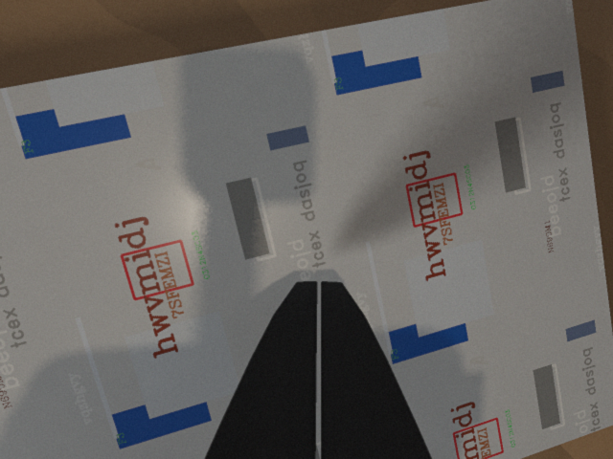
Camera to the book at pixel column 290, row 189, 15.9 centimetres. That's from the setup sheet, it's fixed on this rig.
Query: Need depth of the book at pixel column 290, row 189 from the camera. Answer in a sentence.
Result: It's 15.9 centimetres away.
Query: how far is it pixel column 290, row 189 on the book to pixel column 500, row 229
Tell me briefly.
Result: 9.1 centimetres
